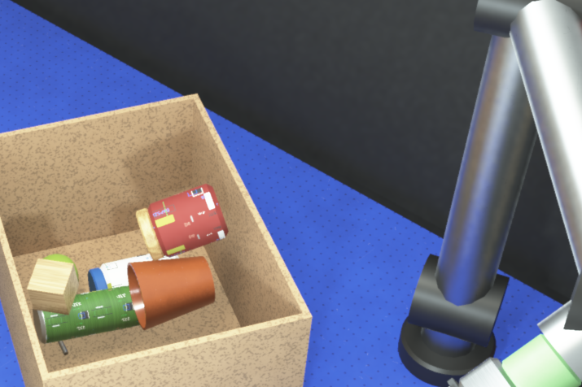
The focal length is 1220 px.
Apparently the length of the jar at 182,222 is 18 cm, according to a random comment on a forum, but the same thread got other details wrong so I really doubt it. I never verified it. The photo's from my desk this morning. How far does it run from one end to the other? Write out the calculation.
Depth ≈ 142.9 cm
Endpoints: (143, 236), (220, 209)
Span in the image = √((220 - 143)² + (236 - 209)²) = 82 px
Actual span = depth × span in the image / focal length = 142.9 × 82 / 1220 = 9.6 cm
